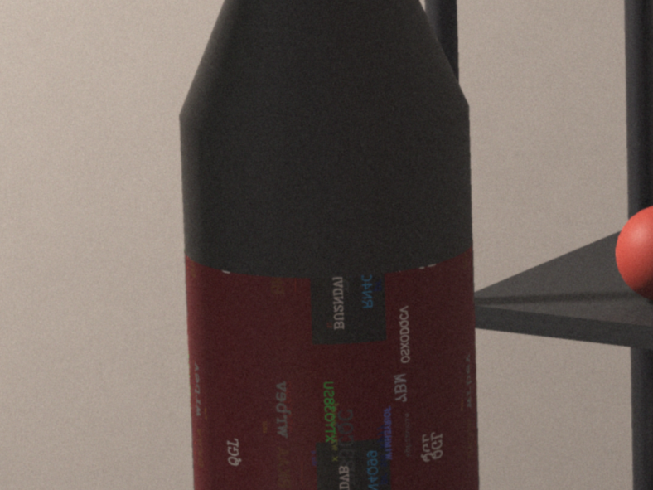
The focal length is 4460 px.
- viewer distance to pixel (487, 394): 174.6 in
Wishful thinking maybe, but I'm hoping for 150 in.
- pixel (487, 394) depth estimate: 174.6 in
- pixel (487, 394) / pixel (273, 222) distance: 130.2 in
